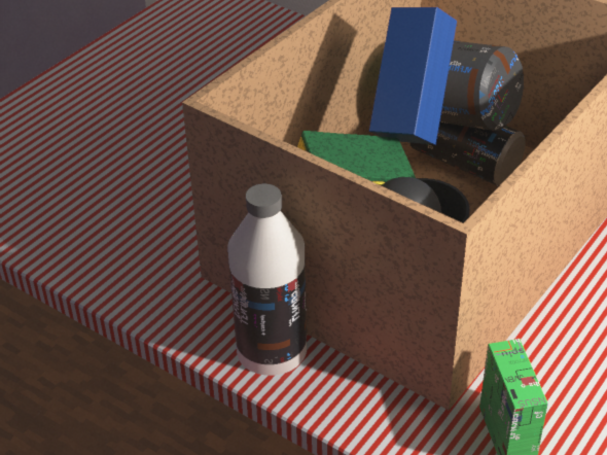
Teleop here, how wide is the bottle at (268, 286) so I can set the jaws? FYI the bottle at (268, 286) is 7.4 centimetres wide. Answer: 7.4 centimetres
